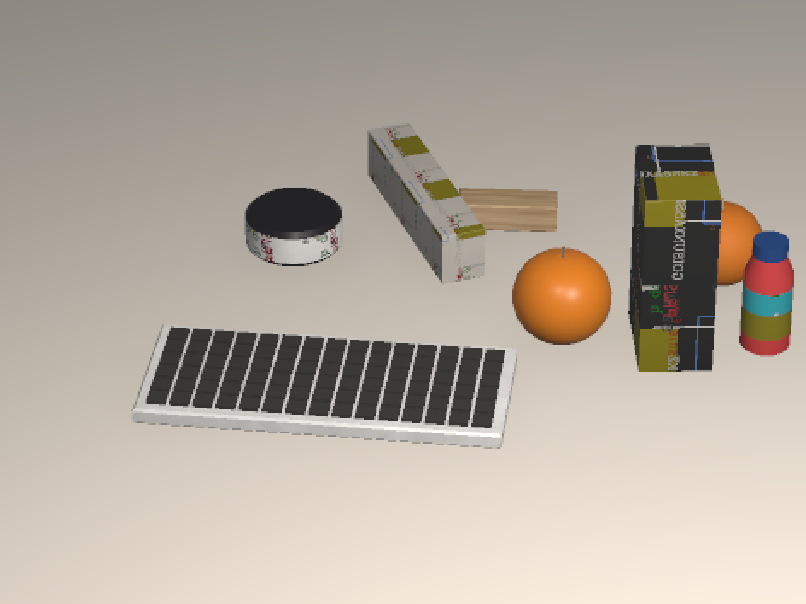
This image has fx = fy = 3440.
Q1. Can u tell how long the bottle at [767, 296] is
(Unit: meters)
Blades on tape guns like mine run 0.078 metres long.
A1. Roughly 0.11 metres.

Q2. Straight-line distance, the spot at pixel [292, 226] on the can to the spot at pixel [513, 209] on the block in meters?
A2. Roughly 0.2 metres.

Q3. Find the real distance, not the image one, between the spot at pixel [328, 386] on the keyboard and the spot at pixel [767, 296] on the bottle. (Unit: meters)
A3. Roughly 0.37 metres.

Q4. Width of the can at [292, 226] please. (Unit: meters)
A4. Roughly 0.08 metres.

